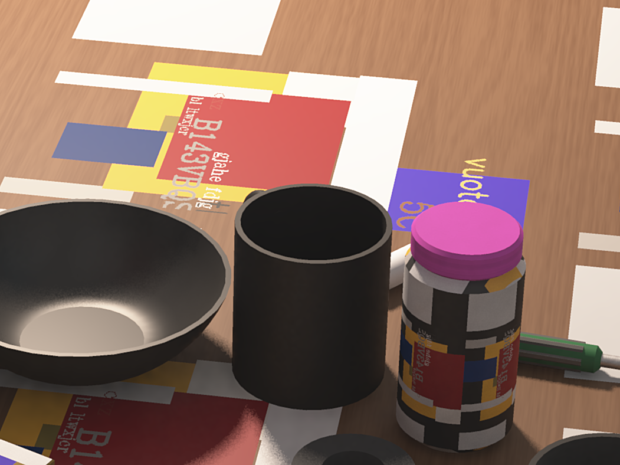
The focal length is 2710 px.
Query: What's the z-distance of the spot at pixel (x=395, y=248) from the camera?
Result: 5.1 ft
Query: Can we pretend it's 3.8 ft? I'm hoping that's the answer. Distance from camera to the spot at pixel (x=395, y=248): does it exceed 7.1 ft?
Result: No
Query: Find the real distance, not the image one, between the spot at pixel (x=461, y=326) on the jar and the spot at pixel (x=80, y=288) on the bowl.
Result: 0.8 ft
